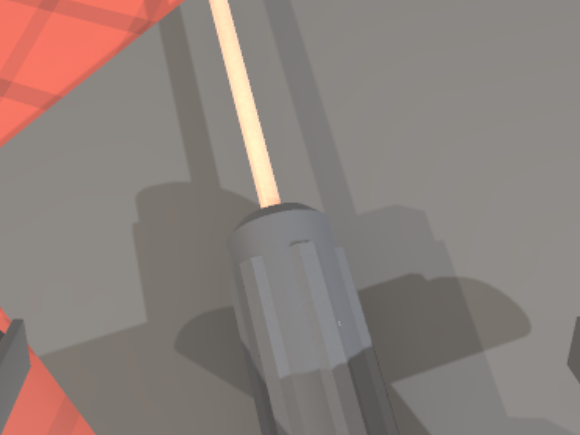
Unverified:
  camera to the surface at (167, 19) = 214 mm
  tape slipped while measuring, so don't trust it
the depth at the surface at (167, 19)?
about 176 mm
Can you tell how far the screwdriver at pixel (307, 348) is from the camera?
about 121 mm
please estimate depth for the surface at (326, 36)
about 170 mm
